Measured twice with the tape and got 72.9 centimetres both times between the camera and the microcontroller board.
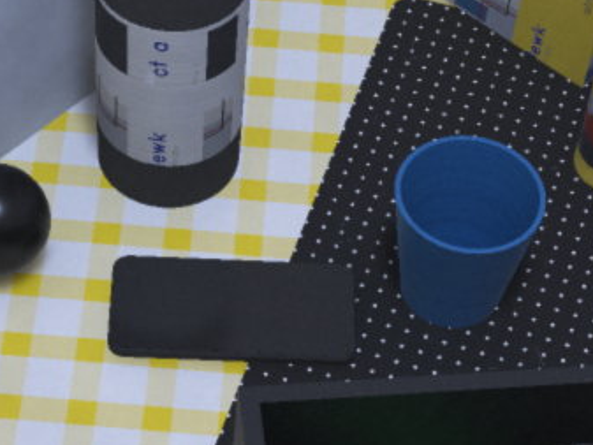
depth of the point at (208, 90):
115.7 centimetres.
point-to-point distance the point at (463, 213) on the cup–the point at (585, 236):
8.6 centimetres.
